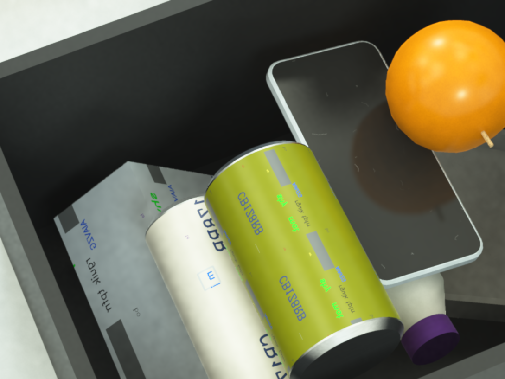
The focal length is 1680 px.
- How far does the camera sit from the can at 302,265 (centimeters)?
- Somewhere near 86.7 cm.
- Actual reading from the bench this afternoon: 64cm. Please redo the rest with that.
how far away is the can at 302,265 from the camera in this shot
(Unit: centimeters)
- That's 64 cm.
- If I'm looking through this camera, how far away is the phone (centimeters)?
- The camera is 70.6 cm from the phone.
